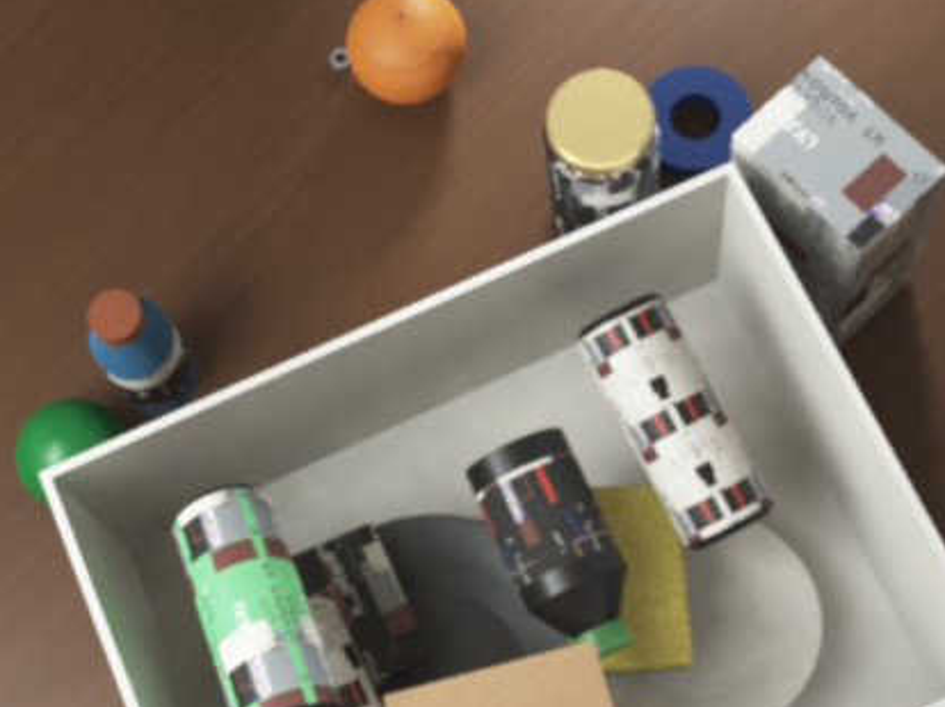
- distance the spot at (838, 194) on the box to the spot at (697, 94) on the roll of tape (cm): 21.2
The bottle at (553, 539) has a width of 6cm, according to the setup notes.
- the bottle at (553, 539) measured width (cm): 6
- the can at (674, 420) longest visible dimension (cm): 14.1
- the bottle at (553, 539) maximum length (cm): 12.8
